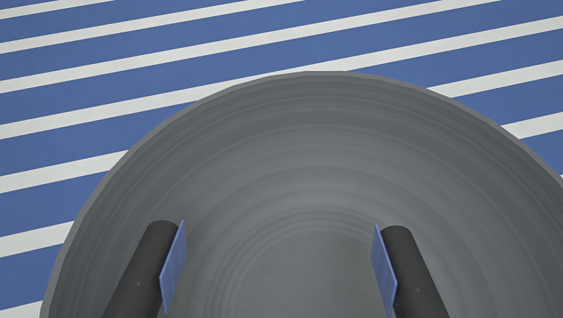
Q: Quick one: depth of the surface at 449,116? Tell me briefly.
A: Close to 0.183 m.
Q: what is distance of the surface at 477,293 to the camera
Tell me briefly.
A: About 0.181 m.
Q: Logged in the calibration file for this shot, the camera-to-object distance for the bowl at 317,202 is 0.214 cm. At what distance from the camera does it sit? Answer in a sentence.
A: It looks closer to 0.214 m, so I'd double-check that 0.214 cm.
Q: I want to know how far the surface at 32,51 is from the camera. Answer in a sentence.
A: Its depth is about 0.289 m.
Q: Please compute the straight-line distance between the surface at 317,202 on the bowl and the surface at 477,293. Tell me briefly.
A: Looks like 0.084 m.
